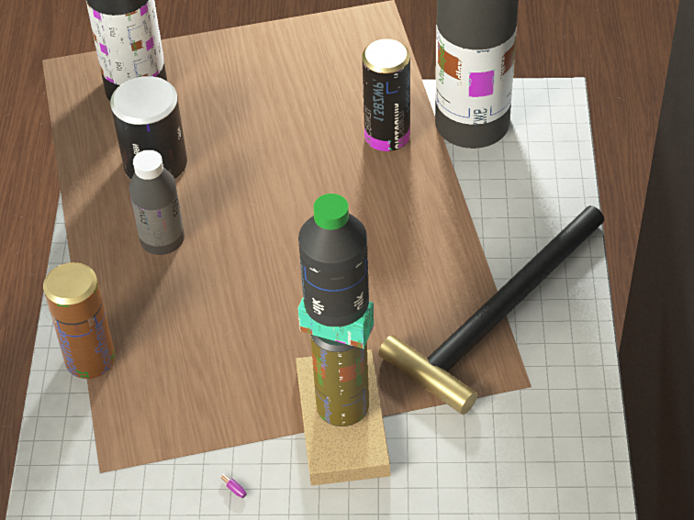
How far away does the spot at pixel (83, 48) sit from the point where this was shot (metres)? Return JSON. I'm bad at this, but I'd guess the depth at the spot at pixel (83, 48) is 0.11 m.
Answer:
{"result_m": 3.03}
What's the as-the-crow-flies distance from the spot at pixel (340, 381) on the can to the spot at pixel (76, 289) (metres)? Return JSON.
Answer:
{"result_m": 0.28}
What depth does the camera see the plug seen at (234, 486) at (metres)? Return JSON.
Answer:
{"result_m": 1.56}
